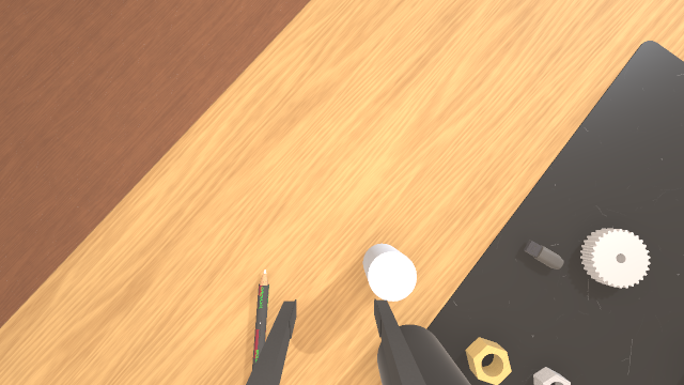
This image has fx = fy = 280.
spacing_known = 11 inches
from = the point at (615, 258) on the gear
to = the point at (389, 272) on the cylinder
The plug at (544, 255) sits 13 inches from the camera.
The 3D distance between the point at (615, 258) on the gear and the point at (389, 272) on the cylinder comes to 11 inches.
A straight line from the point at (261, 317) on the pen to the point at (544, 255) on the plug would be 14 inches long.
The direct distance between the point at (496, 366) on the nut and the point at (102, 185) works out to 70 inches.
